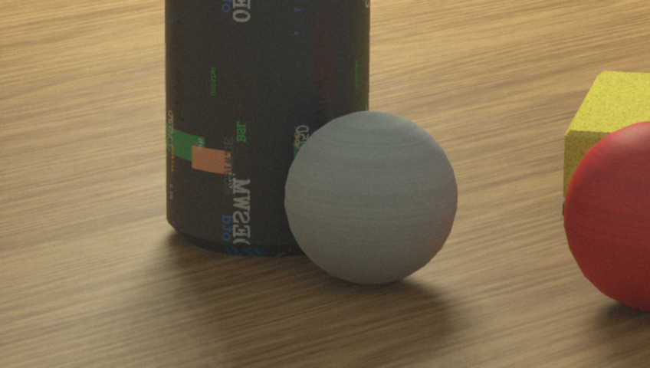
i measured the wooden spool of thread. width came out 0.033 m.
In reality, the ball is 0.056 m wide.
